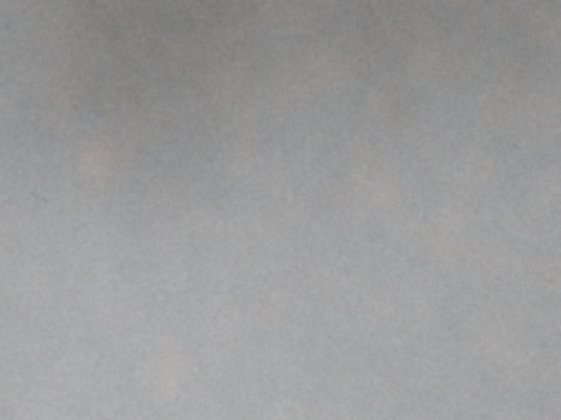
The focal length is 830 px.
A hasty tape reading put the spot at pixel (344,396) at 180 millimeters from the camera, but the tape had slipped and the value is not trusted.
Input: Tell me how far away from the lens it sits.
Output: Approximately 199 millimeters.
